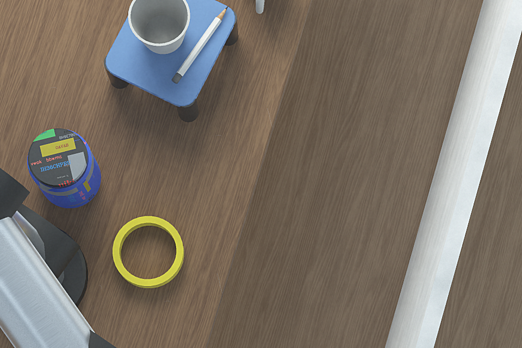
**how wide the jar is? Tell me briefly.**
The width across the jar works out to 8 centimetres.

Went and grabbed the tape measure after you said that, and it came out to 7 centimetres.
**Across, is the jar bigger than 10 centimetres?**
no

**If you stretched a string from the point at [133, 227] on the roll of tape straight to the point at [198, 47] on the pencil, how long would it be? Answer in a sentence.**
The vector from the point at [133, 227] on the roll of tape to the point at [198, 47] on the pencil has a length of 22 centimetres.

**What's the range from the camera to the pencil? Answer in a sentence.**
The distance between the lens and the pencil is 194 centimetres.

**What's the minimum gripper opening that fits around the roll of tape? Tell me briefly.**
Edge to edge, the roll of tape spans 8 centimetres.

